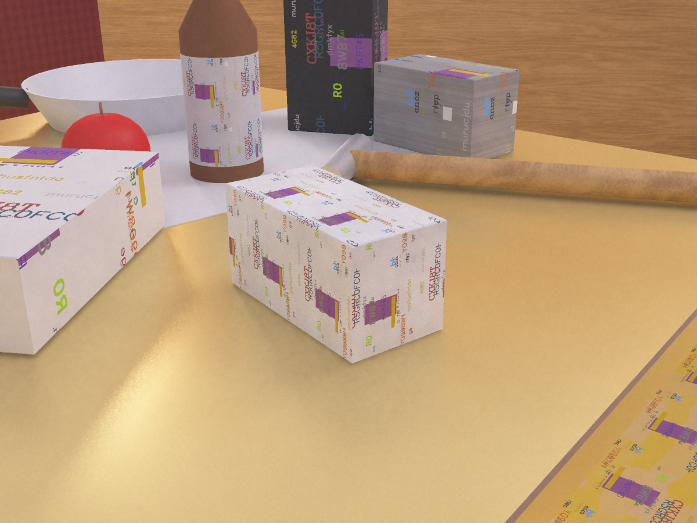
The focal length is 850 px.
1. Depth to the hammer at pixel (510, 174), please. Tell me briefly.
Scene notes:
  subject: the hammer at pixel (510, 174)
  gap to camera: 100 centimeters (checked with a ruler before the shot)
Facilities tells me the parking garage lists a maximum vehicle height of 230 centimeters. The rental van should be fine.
The hammer at pixel (510, 174) sits 100 centimeters from the camera.
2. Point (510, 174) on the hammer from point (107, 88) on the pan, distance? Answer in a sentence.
In the real scene, point (510, 174) on the hammer and point (107, 88) on the pan are separated by 80.3 centimeters, point to point.
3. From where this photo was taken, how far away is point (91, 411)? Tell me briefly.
Point (91, 411) has a depth from the camera of 59 centimeters.
